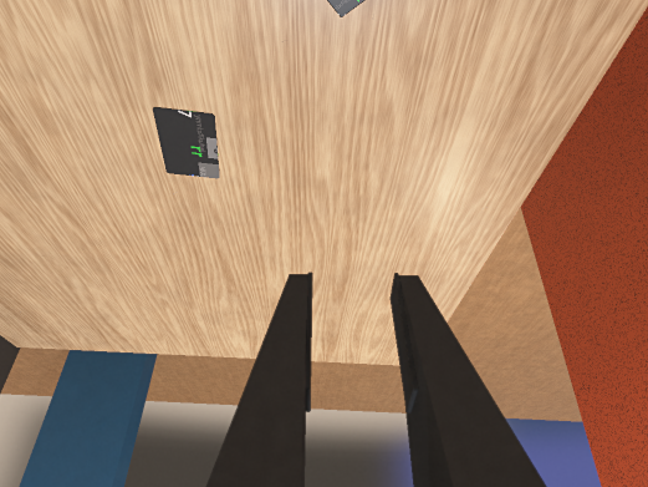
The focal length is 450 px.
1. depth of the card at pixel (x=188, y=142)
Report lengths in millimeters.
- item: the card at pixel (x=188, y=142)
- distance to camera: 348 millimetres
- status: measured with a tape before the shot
348 millimetres.
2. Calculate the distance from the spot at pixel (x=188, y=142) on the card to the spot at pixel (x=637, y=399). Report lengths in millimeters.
644 millimetres.
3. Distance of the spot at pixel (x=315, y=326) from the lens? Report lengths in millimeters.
637 millimetres.
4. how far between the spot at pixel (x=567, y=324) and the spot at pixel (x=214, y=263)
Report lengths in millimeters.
610 millimetres.
